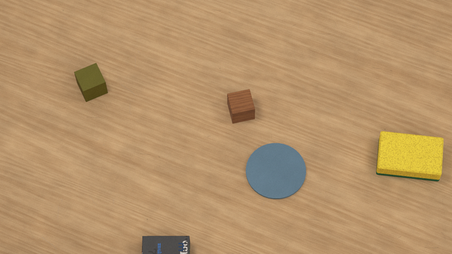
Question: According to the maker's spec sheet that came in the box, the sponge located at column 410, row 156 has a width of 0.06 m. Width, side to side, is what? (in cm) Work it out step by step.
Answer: Actual span = 6.0 cm, as given
Answer: 6.0 cm
